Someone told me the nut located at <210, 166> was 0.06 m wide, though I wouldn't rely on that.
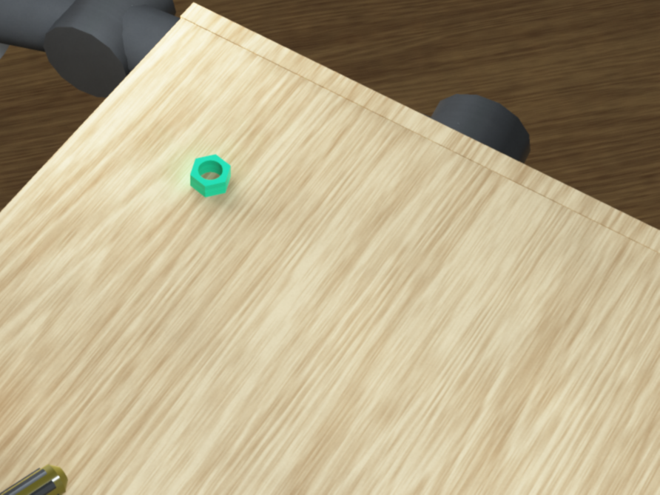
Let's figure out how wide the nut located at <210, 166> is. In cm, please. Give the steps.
Distance: about 56.4 cm
Edges: (190, 175), (230, 175)
Span in pixels = 230 - 190 = 40 px
Focal length: about 1610 px
True span = distance * span in pixels / focal length = 56.4 * 40 / 1610 = 1.4 cm
